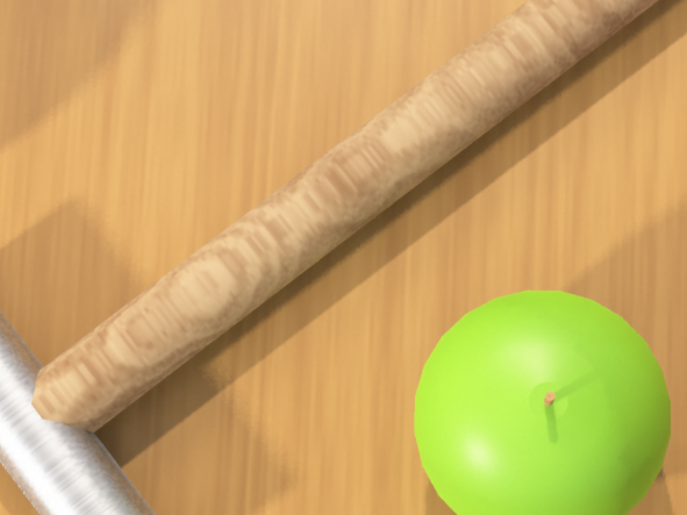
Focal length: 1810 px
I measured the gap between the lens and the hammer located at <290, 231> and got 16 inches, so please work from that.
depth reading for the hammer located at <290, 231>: 16 inches
